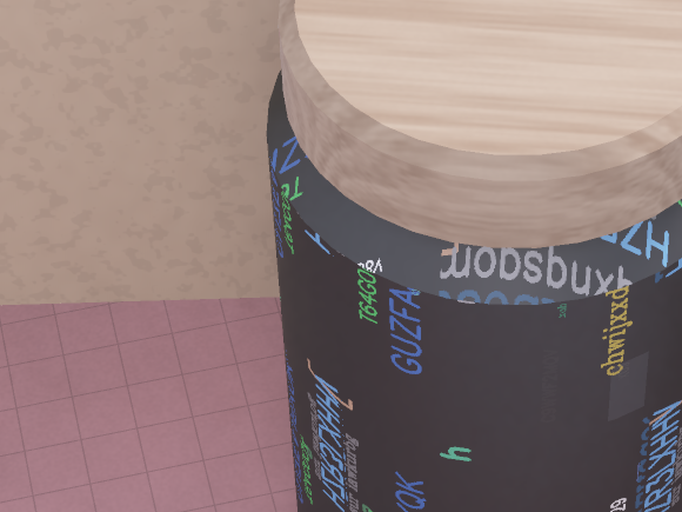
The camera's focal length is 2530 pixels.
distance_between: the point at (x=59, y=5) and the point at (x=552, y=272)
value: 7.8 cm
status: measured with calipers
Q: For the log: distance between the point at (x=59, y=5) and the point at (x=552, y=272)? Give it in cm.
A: 7.8 centimeters.
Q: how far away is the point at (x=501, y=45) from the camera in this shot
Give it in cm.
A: 22.5 centimeters.
